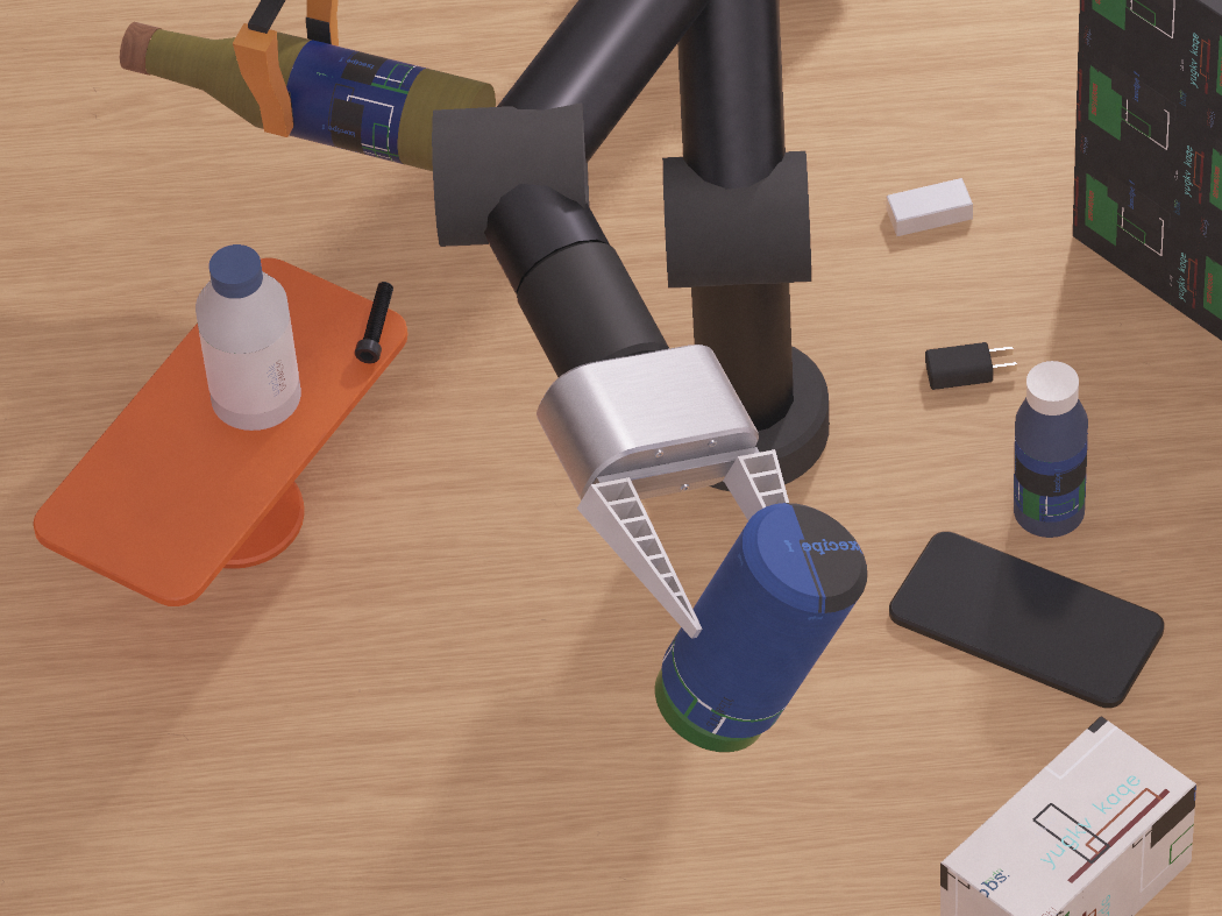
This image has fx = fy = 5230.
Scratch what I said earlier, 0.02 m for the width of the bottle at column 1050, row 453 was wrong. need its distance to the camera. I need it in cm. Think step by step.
True size ≈ 4.1 cm
Opposite edges: (1015, 448), (1086, 450)
Size in pixels = √((1086 − 1015)² + (450 − 448)²) = 71 px
Depth = focal length × true size ÷ size in pixels = 5230 × 4.1 ÷ 71 = 302.0 cm
